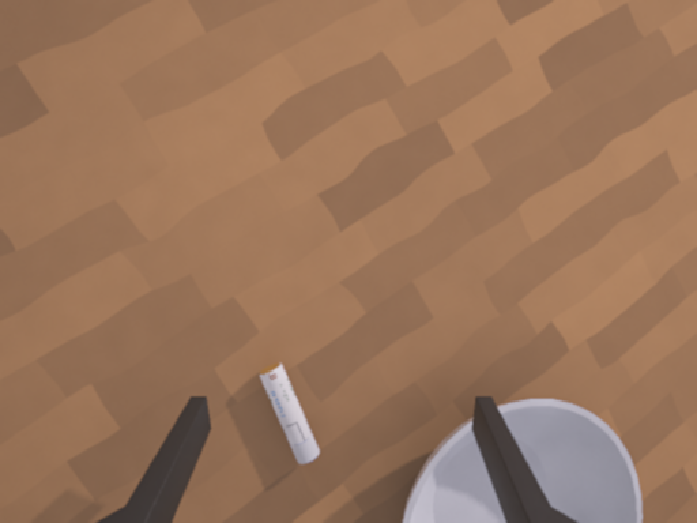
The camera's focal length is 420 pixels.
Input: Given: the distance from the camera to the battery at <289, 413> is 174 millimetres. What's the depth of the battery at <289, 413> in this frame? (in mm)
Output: 174 millimetres
